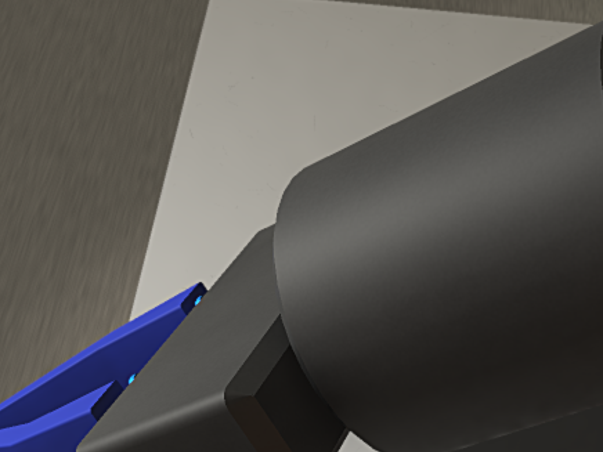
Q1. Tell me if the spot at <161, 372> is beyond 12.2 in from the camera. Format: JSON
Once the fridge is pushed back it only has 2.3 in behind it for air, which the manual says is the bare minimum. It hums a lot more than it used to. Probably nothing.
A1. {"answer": false}

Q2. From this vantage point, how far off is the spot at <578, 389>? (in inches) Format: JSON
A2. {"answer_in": 9}

